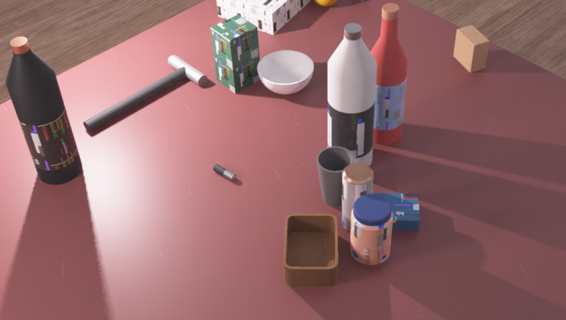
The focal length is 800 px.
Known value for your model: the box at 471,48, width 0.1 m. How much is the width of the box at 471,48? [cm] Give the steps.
Real span = 10.0 cm (as stated)
No estimate is needed, so the answer is 10.0 cm.
